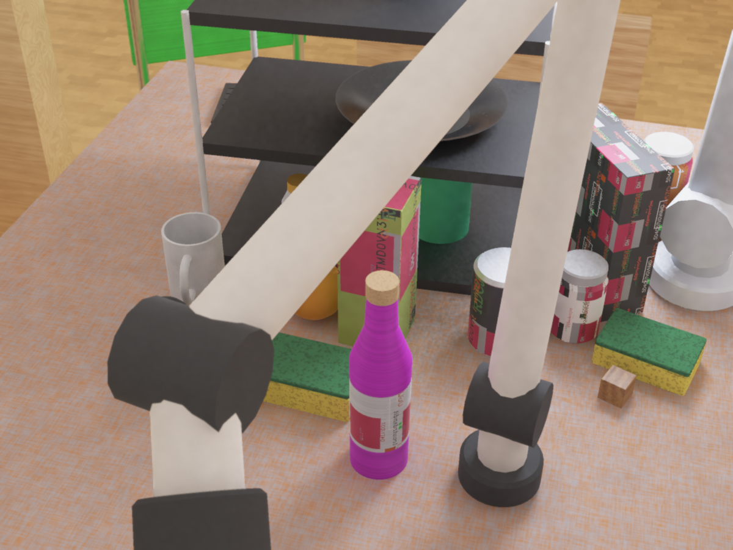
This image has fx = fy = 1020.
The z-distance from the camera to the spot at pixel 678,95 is 351.8 centimetres.
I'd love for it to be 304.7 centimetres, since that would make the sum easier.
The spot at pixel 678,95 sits 351.8 centimetres from the camera.
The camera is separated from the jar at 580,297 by 114.2 centimetres.
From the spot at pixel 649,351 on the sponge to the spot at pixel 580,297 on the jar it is 9.6 centimetres.
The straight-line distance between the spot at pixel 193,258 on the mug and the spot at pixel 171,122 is 47.5 centimetres.
